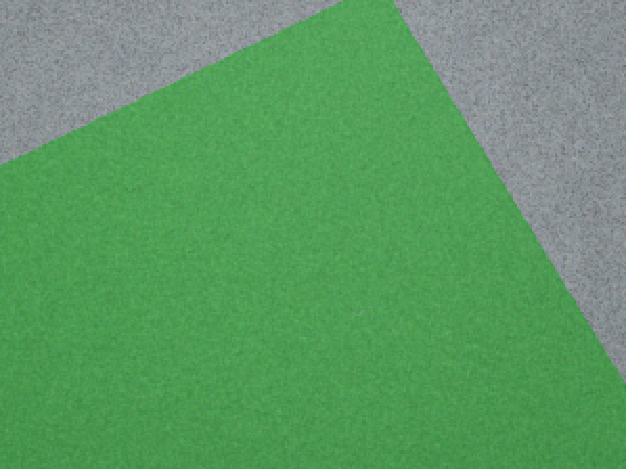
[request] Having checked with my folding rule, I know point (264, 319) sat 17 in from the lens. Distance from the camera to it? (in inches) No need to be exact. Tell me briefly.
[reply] That's 17 in.
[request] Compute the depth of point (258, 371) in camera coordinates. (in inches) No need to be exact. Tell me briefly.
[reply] Depth: 17 in.
